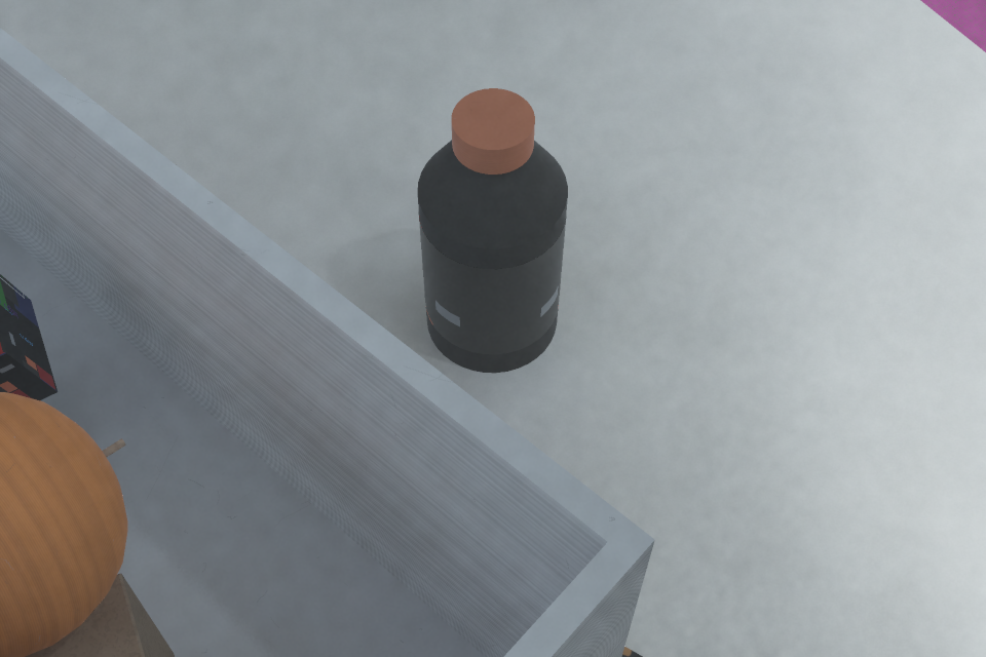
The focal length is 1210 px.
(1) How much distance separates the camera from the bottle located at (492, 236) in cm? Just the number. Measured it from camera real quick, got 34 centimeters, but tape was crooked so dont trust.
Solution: 44.7
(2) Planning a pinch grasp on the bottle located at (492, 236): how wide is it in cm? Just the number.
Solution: 5.5
